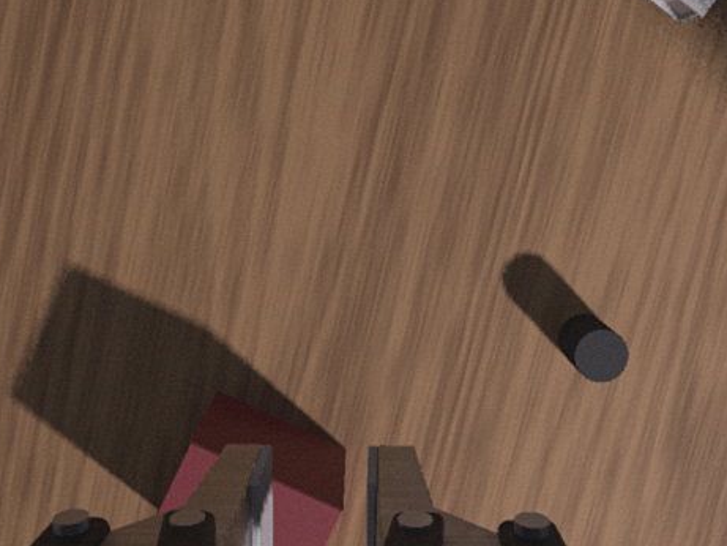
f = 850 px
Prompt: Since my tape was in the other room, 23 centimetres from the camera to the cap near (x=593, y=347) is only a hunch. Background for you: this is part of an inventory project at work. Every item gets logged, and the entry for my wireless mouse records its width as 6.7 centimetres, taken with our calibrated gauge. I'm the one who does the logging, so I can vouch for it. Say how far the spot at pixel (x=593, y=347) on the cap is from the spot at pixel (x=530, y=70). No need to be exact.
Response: 9 centimetres

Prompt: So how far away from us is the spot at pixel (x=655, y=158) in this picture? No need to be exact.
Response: 28 centimetres

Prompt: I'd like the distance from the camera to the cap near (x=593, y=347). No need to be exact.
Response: 27 centimetres

